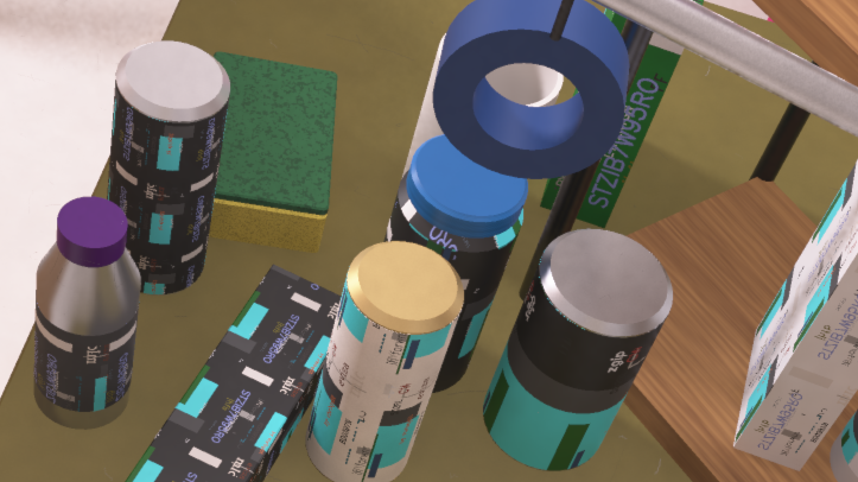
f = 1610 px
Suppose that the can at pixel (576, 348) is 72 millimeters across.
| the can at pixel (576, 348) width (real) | 72 millimeters |
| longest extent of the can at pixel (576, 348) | 148 millimeters |
